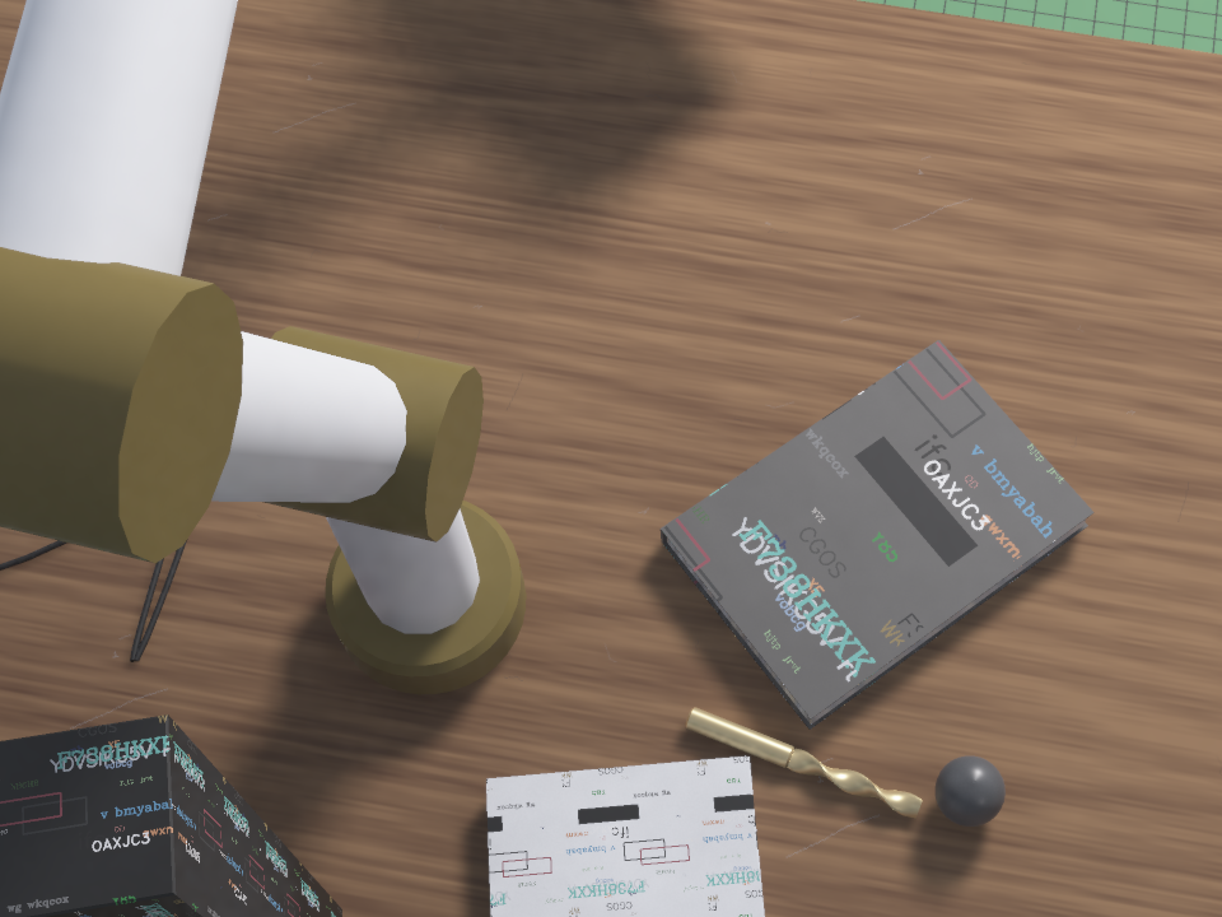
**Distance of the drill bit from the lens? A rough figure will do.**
Somewhere near 89cm.

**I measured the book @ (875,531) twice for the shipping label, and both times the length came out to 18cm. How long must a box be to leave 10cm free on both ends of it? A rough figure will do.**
It works out to 38cm.

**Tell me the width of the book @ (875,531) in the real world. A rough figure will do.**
12cm wide.

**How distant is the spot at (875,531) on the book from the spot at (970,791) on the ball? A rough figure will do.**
I get 14cm.

